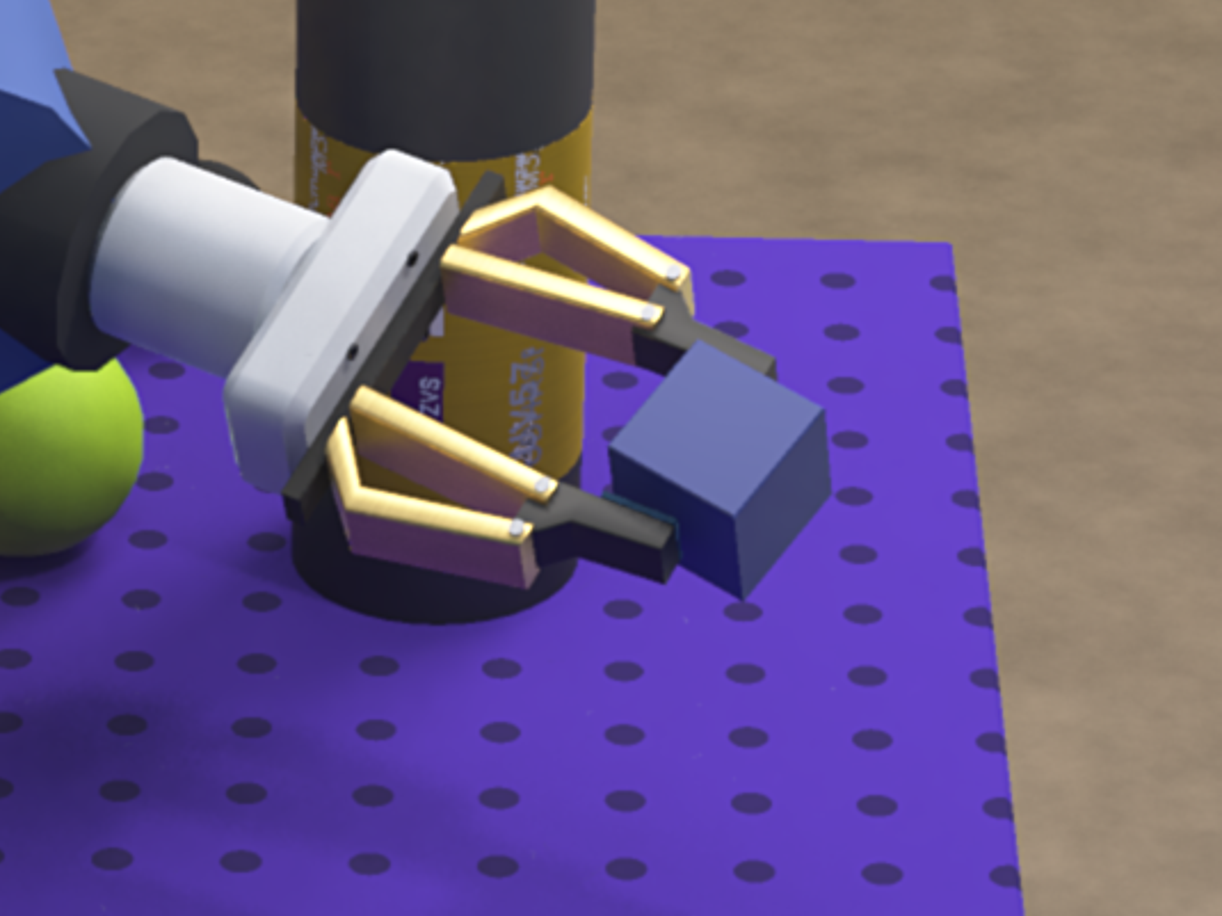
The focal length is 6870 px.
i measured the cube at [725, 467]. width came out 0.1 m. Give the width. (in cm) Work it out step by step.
Physical size ≈ 10.0 cm (from the question)
No estimate is needed, so the answer is 10.0 cm.
